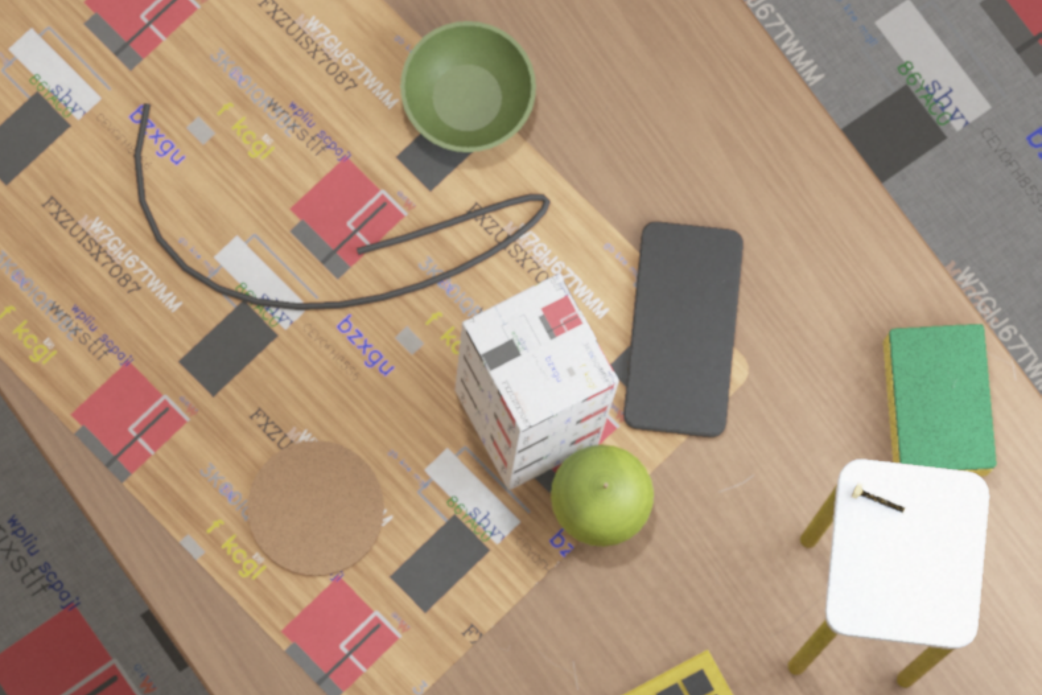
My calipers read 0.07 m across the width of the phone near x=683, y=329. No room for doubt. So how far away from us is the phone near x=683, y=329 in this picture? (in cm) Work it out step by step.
Real span ≈ 7.0 cm (from the question)
Edge pixels: (633, 324), (734, 334)
Span in the image = √((734 - 633)² + (334 - 324)²) = 101 px
Focal length ≈ 3700 px
Depth = focal length × real span / span in the image = 3700 × 7.0 / 101 = 256.4 cm
